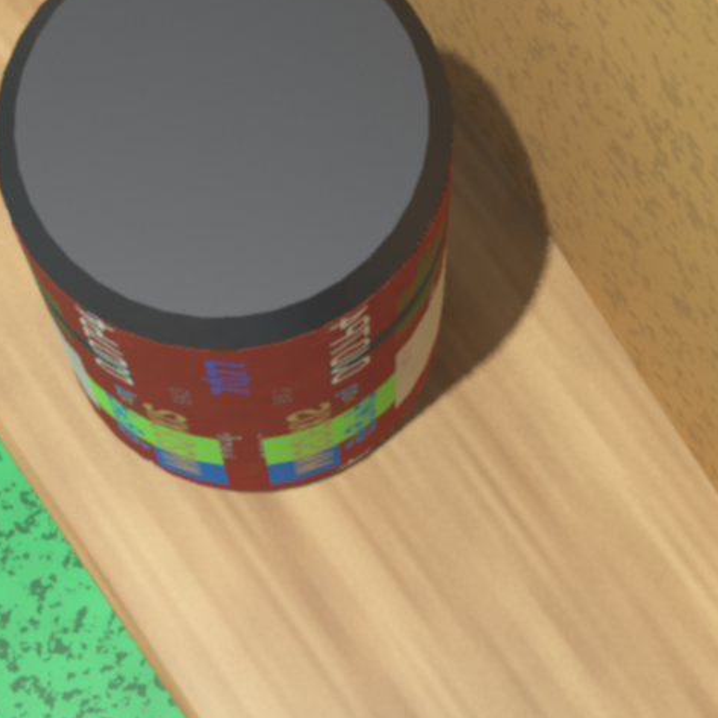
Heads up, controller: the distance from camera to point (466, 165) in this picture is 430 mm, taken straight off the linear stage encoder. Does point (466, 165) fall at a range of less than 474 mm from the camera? yes
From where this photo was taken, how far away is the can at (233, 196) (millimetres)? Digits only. 336
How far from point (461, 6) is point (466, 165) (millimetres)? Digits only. 38
